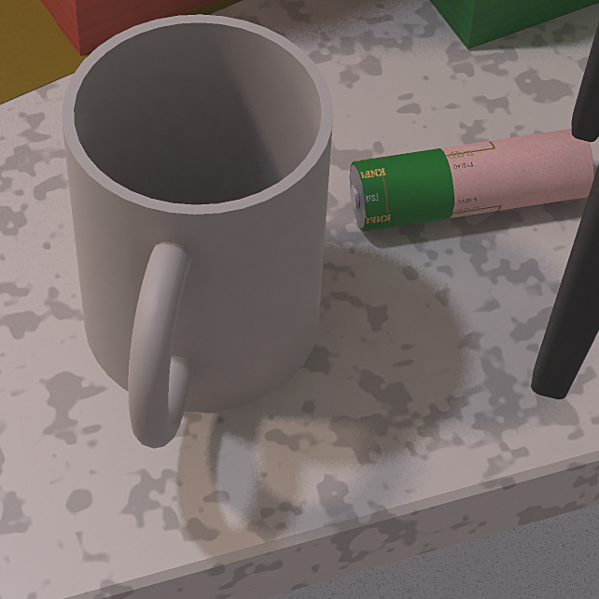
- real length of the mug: 4 inches
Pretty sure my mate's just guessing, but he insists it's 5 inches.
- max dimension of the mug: 4 inches
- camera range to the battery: 21 inches
